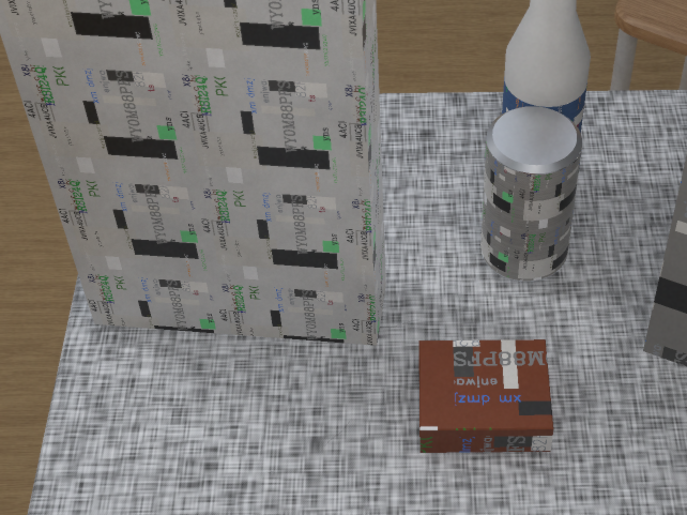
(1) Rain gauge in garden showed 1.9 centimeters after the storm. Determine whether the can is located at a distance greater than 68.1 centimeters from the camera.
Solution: yep
